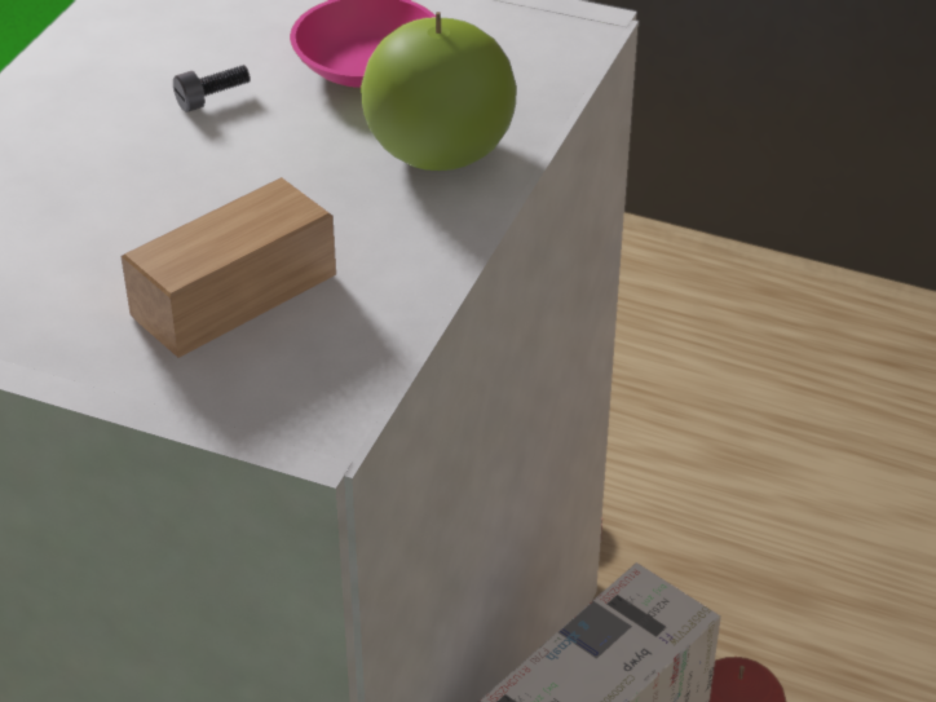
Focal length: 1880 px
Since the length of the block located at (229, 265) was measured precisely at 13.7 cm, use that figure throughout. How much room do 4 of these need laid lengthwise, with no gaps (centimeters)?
54.8 cm
